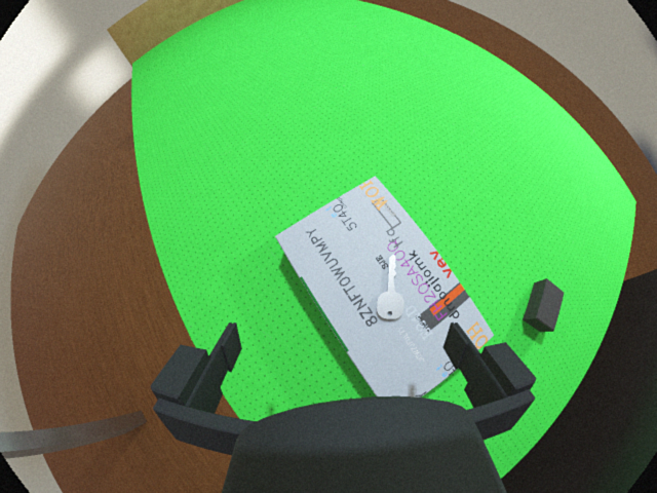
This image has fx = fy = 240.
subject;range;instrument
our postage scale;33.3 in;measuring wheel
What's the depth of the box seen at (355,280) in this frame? 7.8 in from the camera.
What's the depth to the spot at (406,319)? The depth is 7.2 in.
